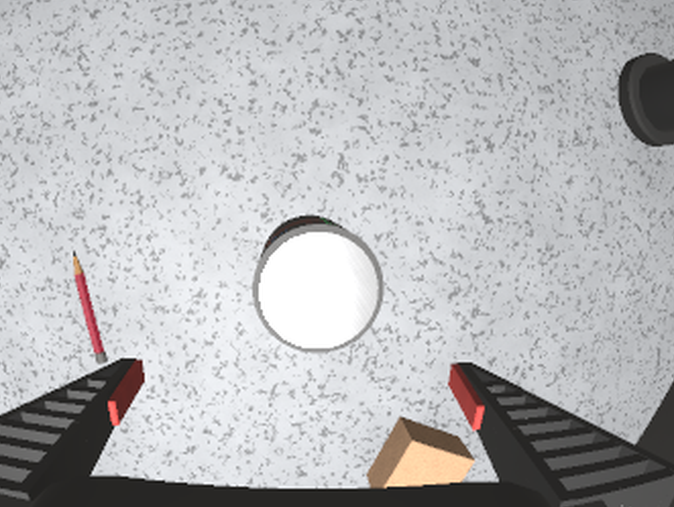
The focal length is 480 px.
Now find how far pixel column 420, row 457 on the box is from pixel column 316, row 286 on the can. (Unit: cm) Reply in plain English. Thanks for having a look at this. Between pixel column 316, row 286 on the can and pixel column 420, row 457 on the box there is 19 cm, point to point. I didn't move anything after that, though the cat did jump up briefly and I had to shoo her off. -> The answer is 19 cm.
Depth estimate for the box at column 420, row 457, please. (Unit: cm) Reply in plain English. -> The depth is 35.5 cm.
